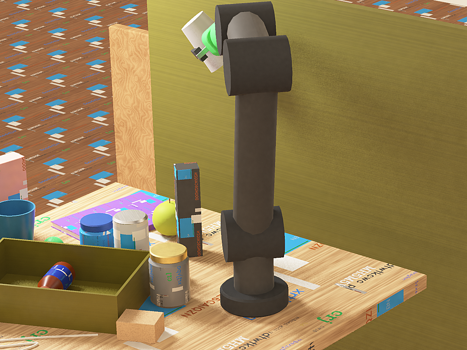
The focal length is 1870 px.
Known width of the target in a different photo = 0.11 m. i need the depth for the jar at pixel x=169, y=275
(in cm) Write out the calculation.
True size ≈ 7.2 cm
Endpoints: (149, 276), (189, 274)
Size in pixels = sqrt((189 - 149)^2 + (276 - 274)^2) = 40 px
Distance = focal length * true size / size in pixels = 1870 * 7.2 / 40 = 336.6 cm
